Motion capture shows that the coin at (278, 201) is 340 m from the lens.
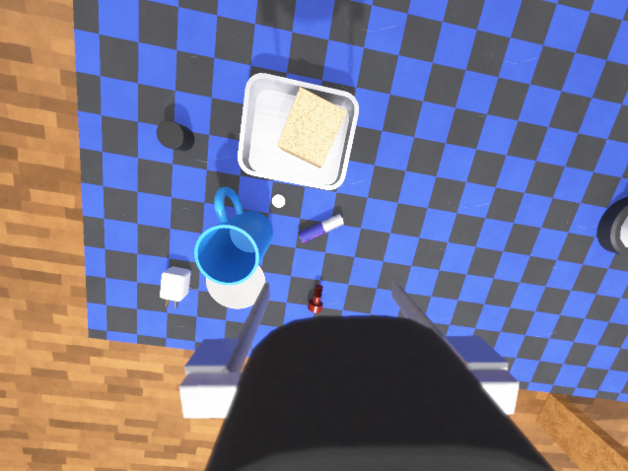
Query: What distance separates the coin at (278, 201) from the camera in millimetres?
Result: It looks closer to 341 millimeters, so I'd double-check that 340 m.
